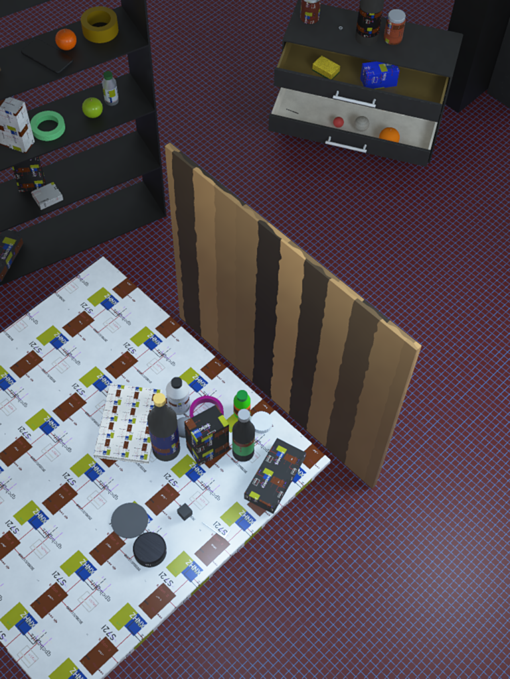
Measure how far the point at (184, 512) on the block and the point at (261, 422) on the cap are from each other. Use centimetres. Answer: 33
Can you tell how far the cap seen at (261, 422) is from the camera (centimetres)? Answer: 272
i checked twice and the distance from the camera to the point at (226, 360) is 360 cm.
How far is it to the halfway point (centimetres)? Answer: 180
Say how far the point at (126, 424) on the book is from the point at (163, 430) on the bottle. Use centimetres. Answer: 23
